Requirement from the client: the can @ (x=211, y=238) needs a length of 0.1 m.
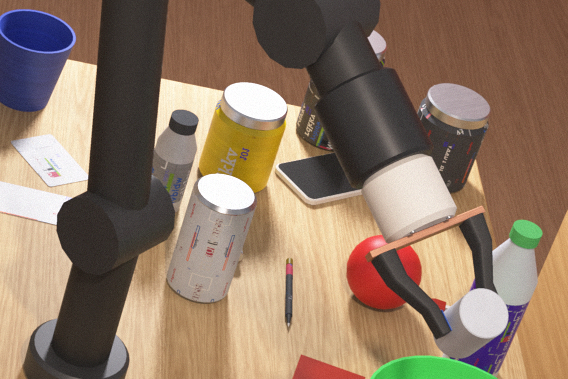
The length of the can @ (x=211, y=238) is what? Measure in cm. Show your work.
Depth ≈ 198.8 cm
Edges: (191, 301), (231, 176)
Apparent size = √((231 − 191)² + (301 − 176)²) = 131 px
Focal length ≈ 1960 px
Actual size = depth × apparent size ÷ focal length = 198.8 × 131 ÷ 1960 = 13.3 cm
